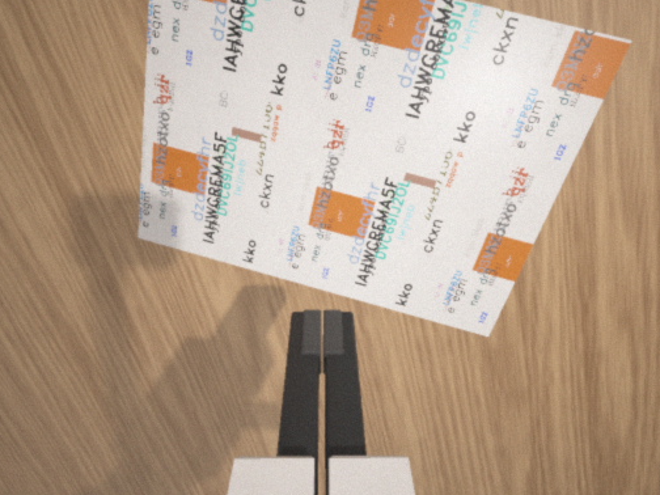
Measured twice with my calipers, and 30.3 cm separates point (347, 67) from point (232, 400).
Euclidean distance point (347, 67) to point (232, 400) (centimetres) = 30.3
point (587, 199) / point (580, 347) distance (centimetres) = 11.7
